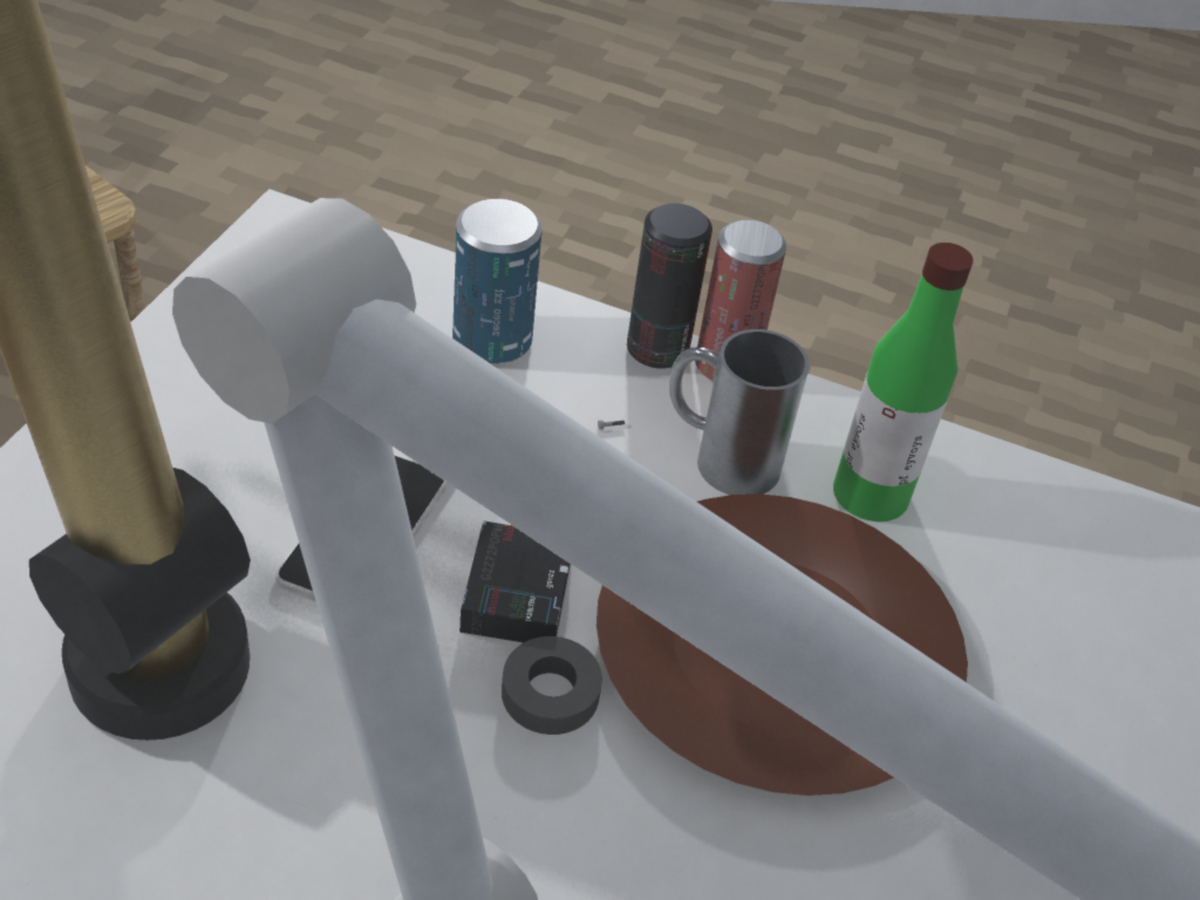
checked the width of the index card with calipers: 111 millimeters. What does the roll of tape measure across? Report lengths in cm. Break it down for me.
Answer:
Distance from the camera ≈ 96.0 cm
Opposite edges: (502, 685), (601, 685)
Size in pixels = 601 - 502 = 99 px
Focal length ≈ 1470 px
True size = distance from the camera × size in pixels / focal length = 96.0 × 99 / 1470 = 6.5 cm
